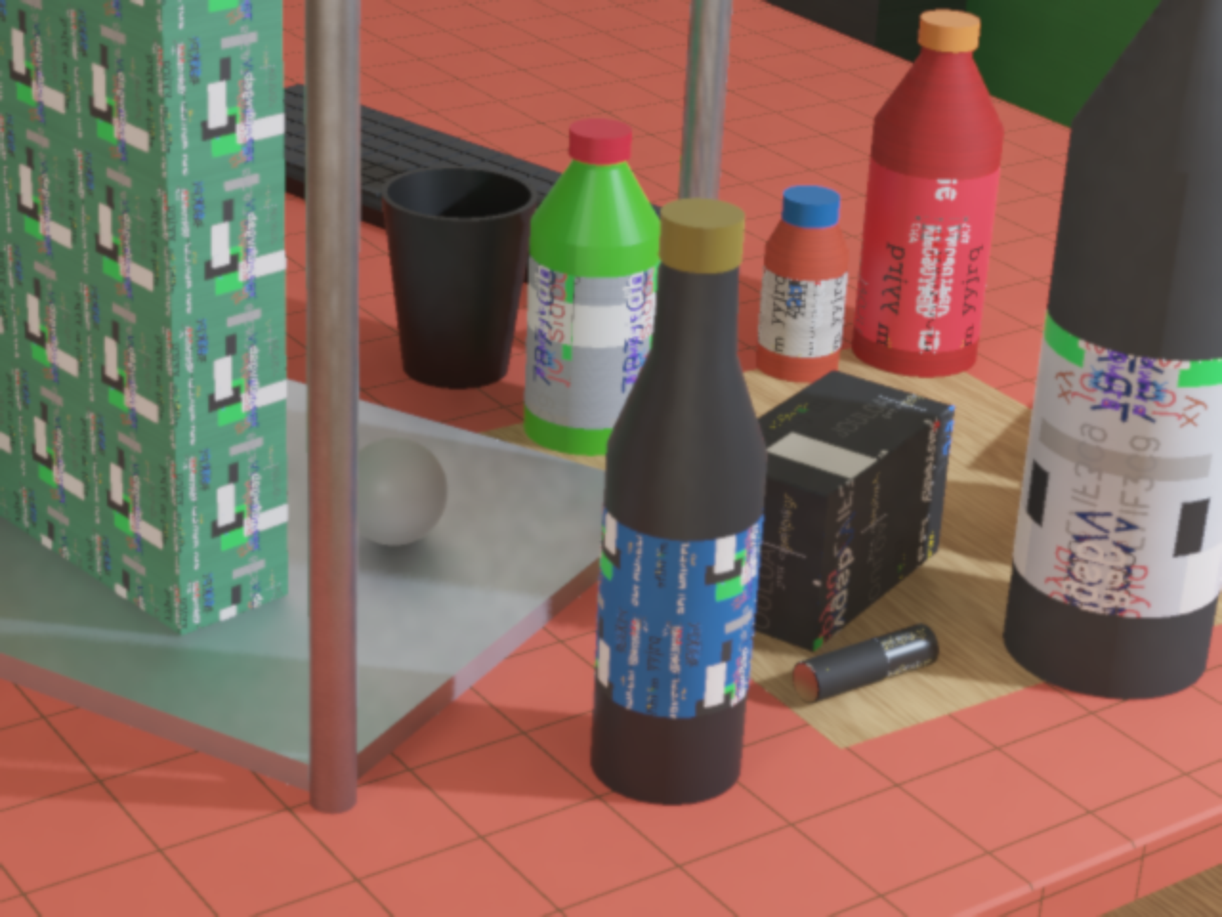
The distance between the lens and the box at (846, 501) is 41.7 in.
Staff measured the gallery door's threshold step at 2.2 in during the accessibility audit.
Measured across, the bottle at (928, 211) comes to 2.6 in.
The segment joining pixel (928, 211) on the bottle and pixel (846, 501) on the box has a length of 11.4 in.
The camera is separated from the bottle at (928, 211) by 51.2 in.
